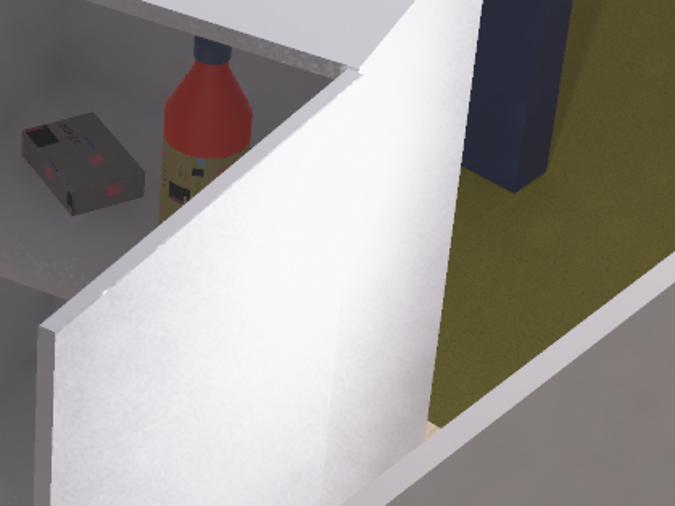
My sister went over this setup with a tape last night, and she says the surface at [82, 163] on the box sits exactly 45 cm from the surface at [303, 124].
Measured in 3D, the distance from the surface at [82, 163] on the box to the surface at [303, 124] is 45 cm.
